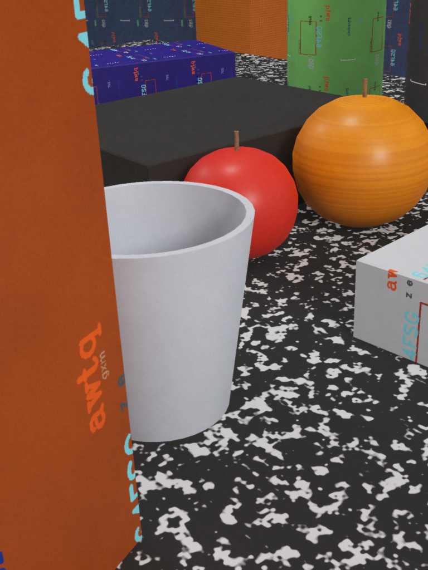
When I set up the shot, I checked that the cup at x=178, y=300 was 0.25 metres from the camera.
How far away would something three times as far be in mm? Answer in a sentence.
That would be 750 millimetres.

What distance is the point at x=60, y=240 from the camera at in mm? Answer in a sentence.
The camera is 179 millimetres from the point at x=60, y=240.

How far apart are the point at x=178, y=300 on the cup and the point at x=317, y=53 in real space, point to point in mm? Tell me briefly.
495 millimetres

